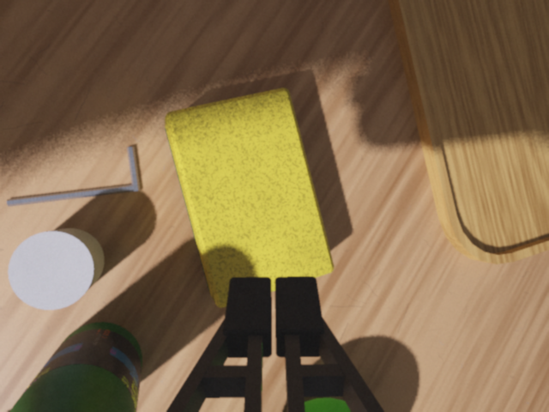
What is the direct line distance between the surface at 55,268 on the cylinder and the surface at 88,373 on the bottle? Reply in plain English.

Straight-line distance, the surface at 55,268 on the cylinder to the surface at 88,373 on the bottle: 5.5 centimeters.

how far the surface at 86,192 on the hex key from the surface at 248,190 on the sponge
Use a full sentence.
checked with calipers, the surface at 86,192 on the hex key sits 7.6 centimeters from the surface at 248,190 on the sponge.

In the real scene, the surface at 86,192 on the hex key and the surface at 248,190 on the sponge are separated by 7.6 centimeters, point to point.

